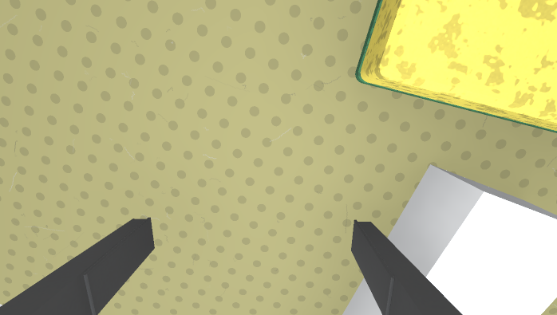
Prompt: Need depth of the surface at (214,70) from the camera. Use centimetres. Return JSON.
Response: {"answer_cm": 9.5}

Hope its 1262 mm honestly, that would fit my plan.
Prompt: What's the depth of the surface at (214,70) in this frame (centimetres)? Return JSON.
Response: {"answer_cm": 9.5}

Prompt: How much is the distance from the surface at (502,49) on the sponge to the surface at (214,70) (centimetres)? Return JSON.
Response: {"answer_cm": 8.7}

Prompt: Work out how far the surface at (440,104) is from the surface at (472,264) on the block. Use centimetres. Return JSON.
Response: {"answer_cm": 5.8}

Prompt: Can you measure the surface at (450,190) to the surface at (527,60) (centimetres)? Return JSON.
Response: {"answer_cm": 4.2}

